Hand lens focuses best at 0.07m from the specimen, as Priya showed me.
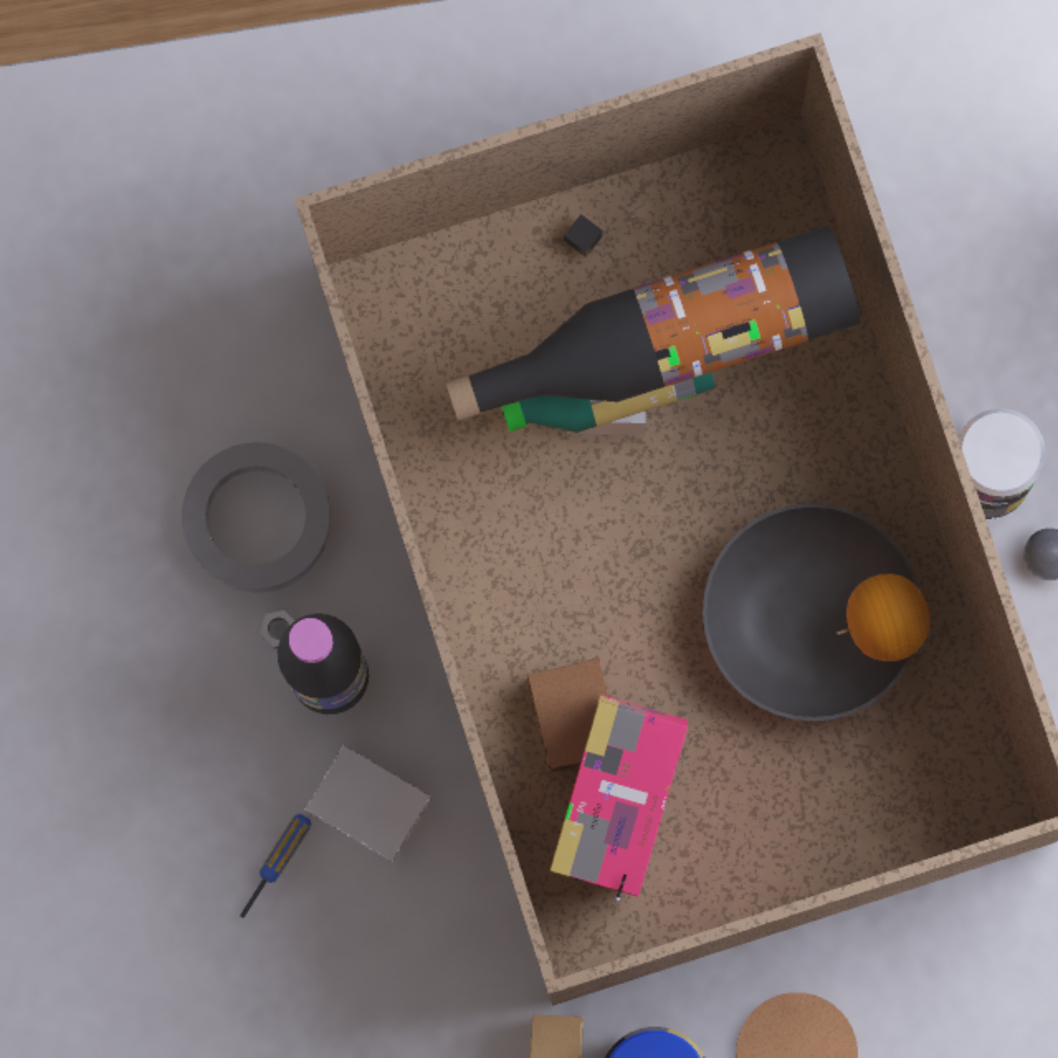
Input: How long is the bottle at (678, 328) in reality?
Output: I make the bottle at (678, 328) about 0.3m.
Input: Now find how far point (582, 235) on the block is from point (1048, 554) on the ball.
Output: 0.43m
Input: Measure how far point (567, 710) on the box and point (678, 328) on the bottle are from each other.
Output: That's roughly 0.32m.
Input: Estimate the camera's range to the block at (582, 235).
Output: It's about 3.46m away.
